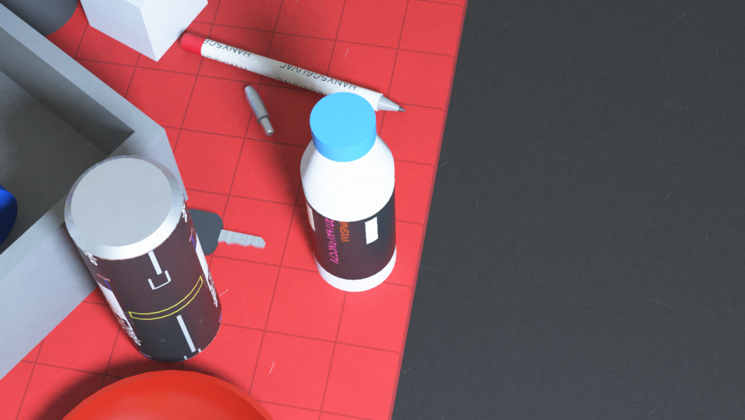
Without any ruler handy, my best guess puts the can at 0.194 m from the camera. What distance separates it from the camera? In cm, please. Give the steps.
Physical size ≈ 5.1 cm
Endpoints: (97, 284), (196, 234)
Apparent size = √((196 - 97)² + (284 - 234)²) = 111 px
Focal length ≈ 1170 px
Distance = focal length · physical size / apparent size = 1170 · 5.1 / 111 = 53.8 cm
